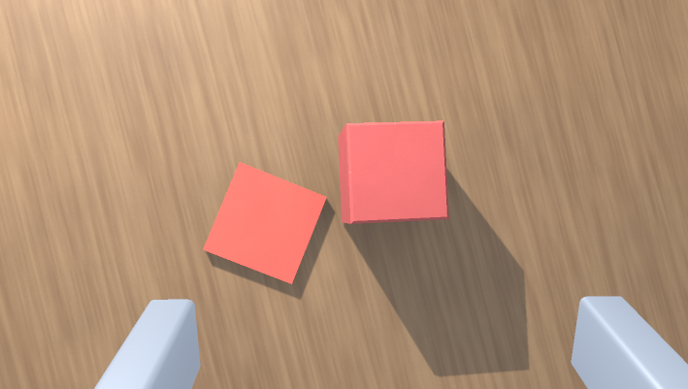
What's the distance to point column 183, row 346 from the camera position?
0.108 m.
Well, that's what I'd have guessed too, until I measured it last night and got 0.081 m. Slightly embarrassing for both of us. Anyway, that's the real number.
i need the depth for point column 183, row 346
0.081 m.
